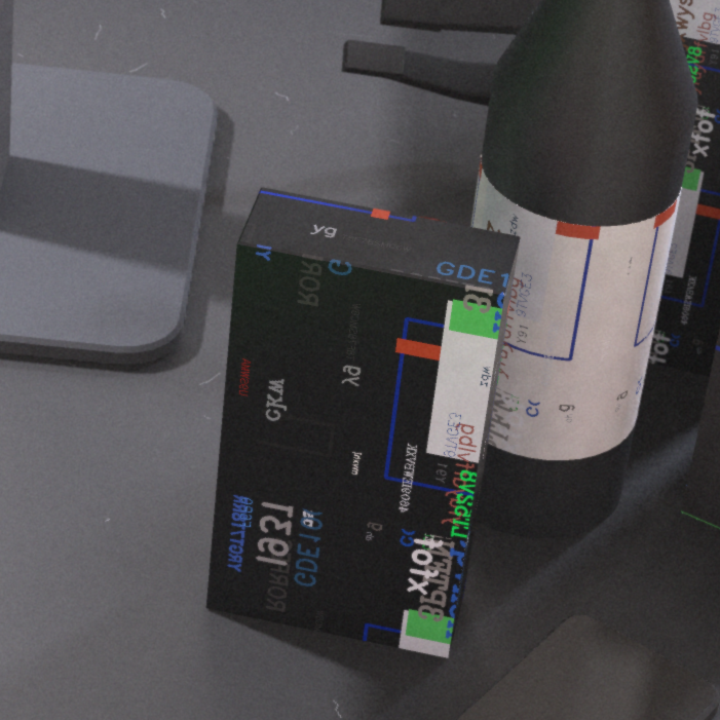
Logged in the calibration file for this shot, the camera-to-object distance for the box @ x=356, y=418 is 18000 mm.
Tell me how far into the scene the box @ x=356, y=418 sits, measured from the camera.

That 18000 mm doesn't fit this picture. I'd estimate 975 mm.

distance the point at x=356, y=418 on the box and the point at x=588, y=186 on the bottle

Approx. 119 mm.

